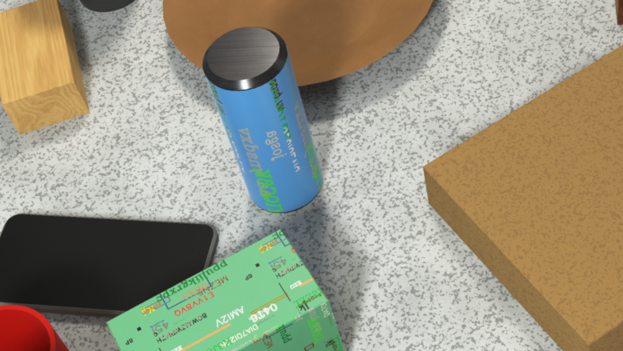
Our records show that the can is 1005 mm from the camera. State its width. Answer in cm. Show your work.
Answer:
Distance: about 100.5 cm (your figure)
Edge pixels: (226, 132), (302, 107)
Span in pixels = sqrt((302 - 226)^2 + (132 - 107)^2) = 80 px
Focal length: about 1130 px
Actual span = distance * span in pixels / focal length = 100.5 * 80 / 1130 = 7.1 cm
